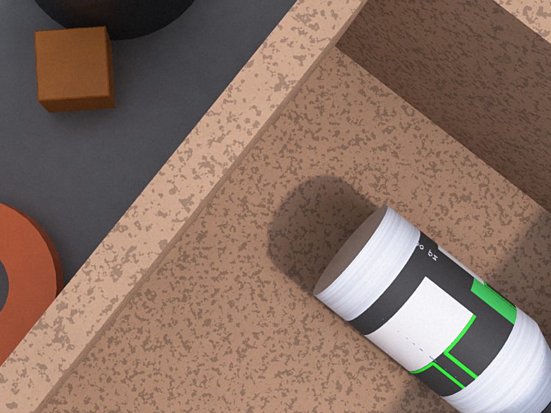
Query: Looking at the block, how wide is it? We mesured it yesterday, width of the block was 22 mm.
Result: 22 mm
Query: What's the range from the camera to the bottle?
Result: 220 mm
